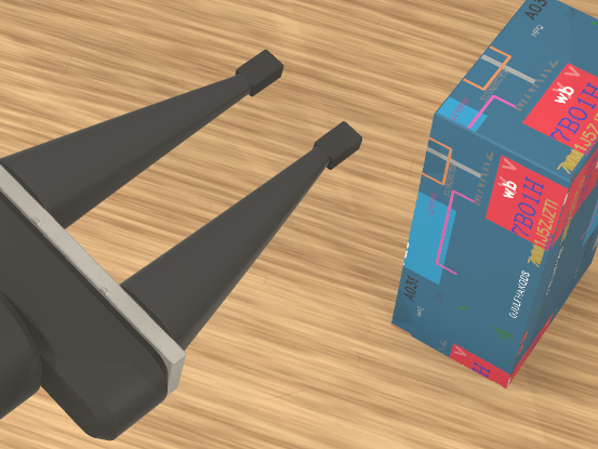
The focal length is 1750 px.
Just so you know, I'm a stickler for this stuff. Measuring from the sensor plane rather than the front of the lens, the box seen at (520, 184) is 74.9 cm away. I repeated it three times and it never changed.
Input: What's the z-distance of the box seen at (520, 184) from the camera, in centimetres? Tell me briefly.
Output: Measured from the camera, the box seen at (520, 184) is 74.9 centimetres away.
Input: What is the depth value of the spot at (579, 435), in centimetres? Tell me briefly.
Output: Relative to the camera, the spot at (579, 435) sits at a depth of 84.4 centimetres.
